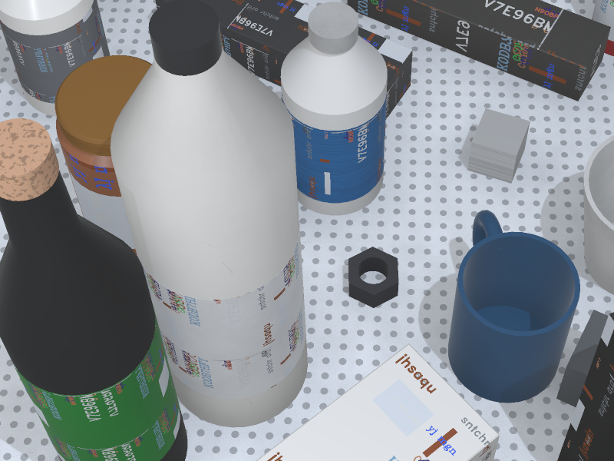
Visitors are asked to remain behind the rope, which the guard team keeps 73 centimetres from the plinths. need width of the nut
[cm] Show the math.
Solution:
Depth ≈ 79.5 cm
Edges: (348, 277), (397, 277)
Size in pixels = 397 − 348 = 49 px
Focal length ≈ 1230 px
Real size = depth × size in pixels / focal length = 79.5 × 49 / 1230 = 3.2 cm
